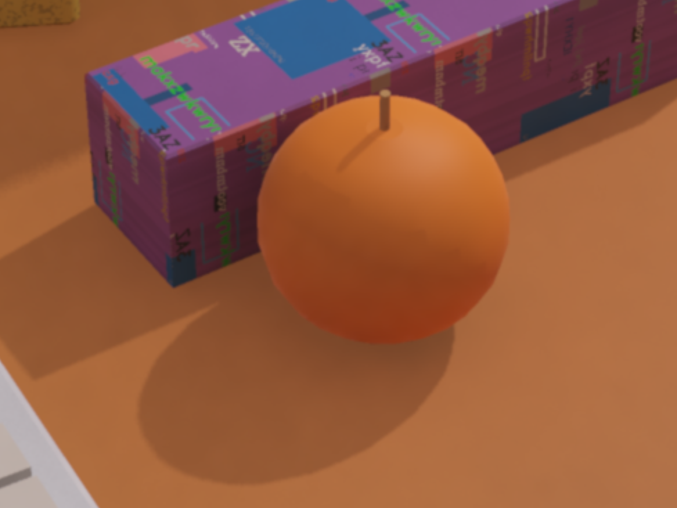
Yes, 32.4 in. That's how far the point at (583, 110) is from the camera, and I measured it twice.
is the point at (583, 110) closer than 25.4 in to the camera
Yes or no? no
